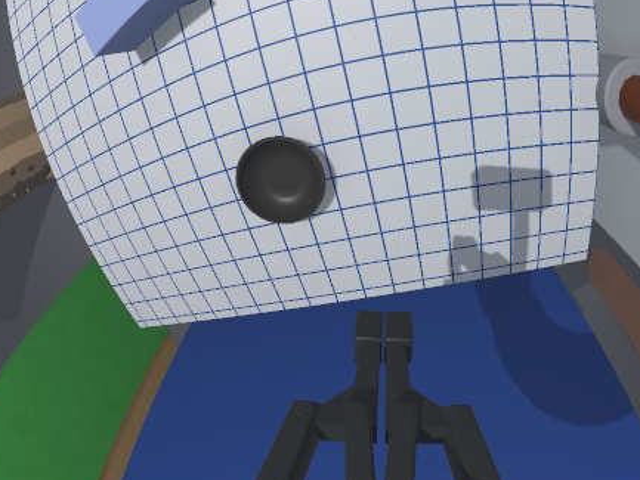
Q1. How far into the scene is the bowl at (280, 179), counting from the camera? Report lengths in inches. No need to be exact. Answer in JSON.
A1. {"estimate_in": 14}

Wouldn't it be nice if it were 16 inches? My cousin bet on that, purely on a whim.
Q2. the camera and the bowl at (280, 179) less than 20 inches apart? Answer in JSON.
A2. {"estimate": true}

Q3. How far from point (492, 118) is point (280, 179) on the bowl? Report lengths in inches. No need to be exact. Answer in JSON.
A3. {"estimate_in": 9}

